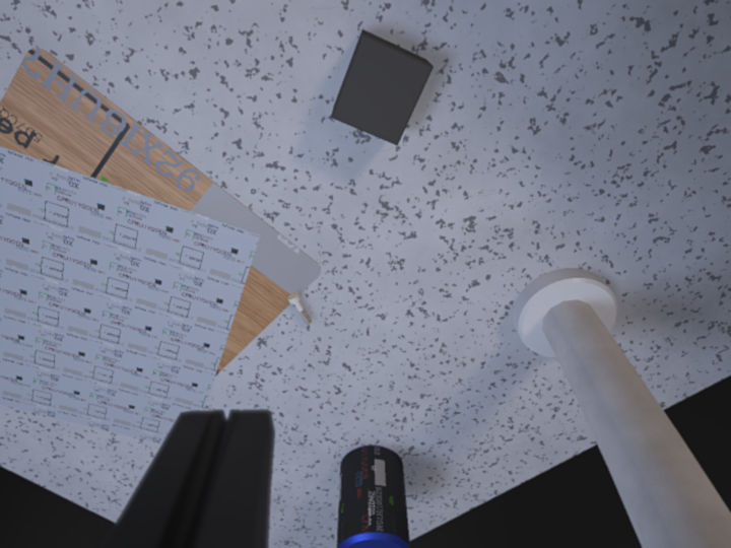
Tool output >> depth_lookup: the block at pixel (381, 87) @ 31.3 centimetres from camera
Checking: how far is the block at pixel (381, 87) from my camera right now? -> 31.3 centimetres from the camera.
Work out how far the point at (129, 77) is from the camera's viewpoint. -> That's 34.8 centimetres.
